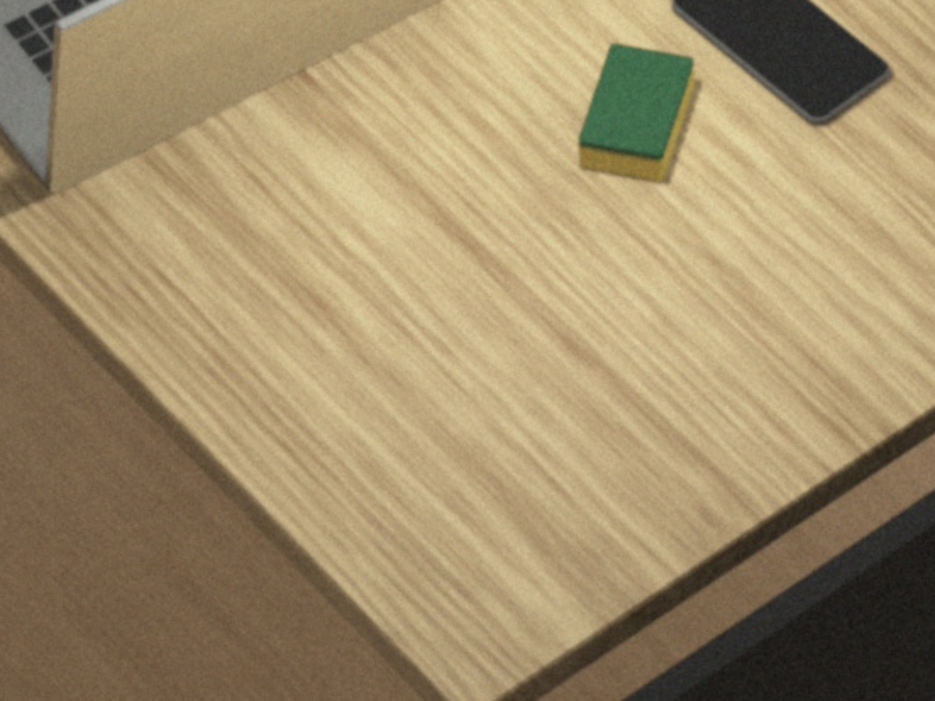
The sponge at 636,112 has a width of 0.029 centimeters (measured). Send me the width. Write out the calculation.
0.029 centimeters can't be right, so I'll go by the picture.
Distance from the camera ≈ 444.1 cm
Opposite edges: (593, 97), (680, 126)
Apparent span = √((680 − 593)² + (126 − 97)²) = 92 px
Focal length ≈ 6590 px
Real span = distance from the camera × apparent span ÷ focal length = 444.1 × 92 ÷ 6590 = 6.2 cm
